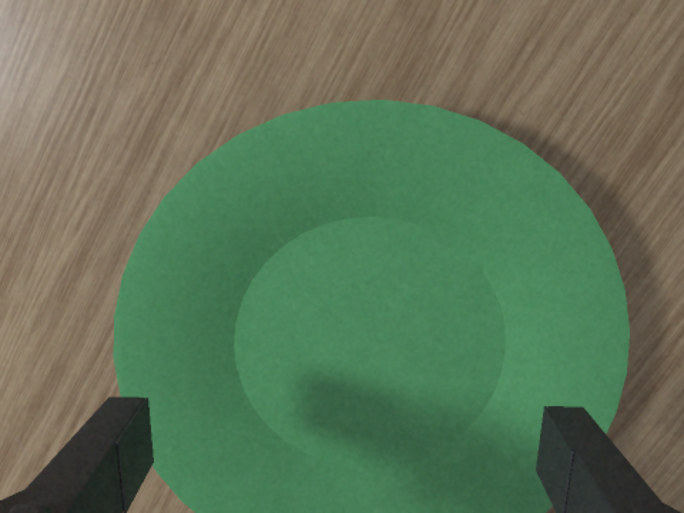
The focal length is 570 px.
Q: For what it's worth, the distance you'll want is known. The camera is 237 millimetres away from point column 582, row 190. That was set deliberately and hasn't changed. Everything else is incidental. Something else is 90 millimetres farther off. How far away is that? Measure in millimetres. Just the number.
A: 327
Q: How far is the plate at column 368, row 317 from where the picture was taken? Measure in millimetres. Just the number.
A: 247
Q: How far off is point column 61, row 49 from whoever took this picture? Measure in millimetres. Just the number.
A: 226
